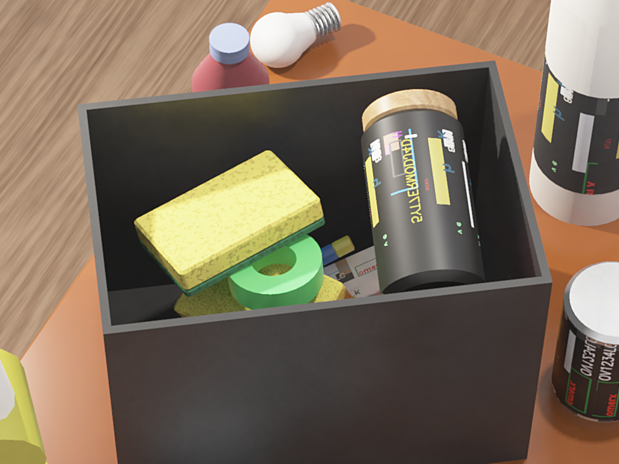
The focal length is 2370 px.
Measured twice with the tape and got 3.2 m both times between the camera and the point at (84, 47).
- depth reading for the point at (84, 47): 3.2 m
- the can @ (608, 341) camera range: 1.66 m
